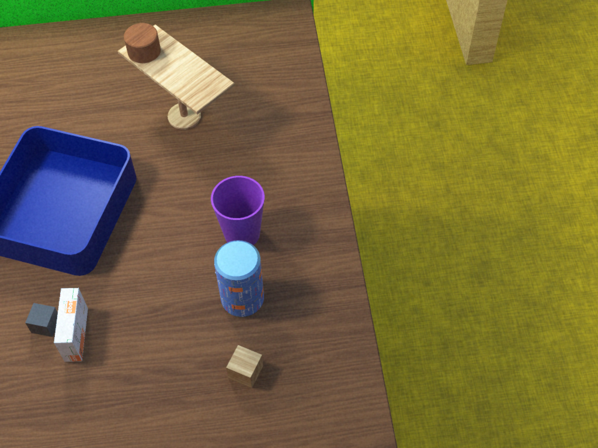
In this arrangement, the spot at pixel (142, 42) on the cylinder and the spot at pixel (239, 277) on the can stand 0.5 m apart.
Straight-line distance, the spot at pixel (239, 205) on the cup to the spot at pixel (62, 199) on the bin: 0.3 m.
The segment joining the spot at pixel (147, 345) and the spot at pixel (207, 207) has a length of 0.3 m.
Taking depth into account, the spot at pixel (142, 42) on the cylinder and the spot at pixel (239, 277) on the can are 0.5 m apart.
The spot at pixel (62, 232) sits 1.6 m from the camera.
